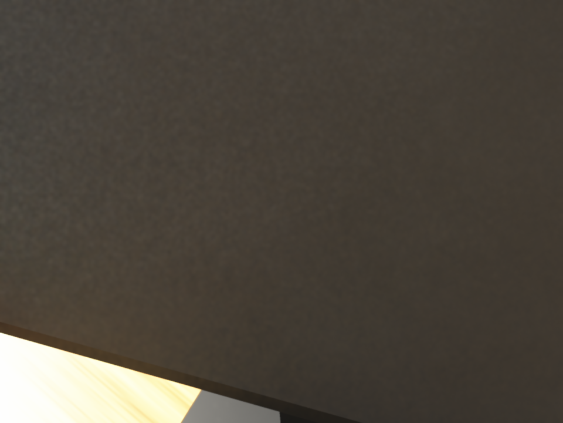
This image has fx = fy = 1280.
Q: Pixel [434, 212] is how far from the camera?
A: approximately 58.3 centimeters
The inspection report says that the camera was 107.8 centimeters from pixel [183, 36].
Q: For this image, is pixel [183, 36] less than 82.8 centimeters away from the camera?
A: no
